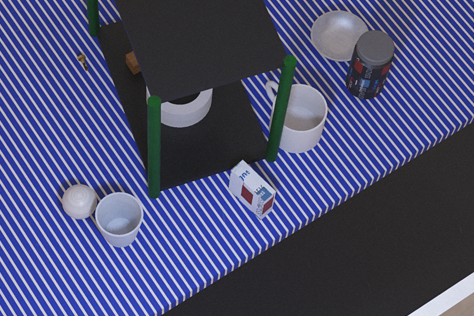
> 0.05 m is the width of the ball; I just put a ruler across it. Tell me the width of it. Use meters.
0.05 m
